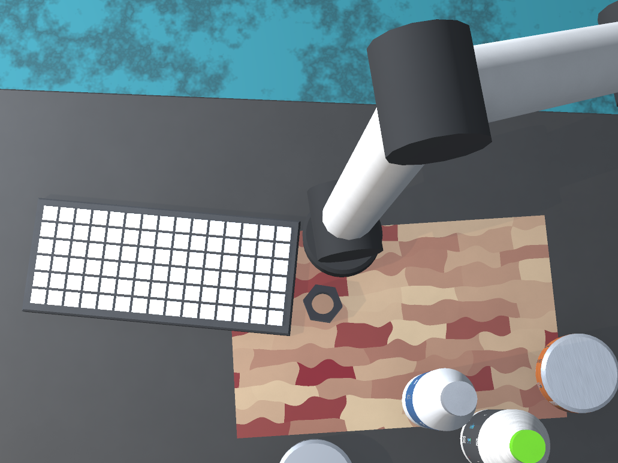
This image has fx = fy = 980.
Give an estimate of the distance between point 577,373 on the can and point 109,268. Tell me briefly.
~525 mm
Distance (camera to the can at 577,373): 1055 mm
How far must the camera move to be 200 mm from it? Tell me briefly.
That would be 855 mm.
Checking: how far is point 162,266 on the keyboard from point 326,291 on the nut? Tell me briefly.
185 mm
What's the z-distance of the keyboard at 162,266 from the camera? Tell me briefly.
1095 mm from the camera.
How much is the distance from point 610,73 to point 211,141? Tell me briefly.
550 mm
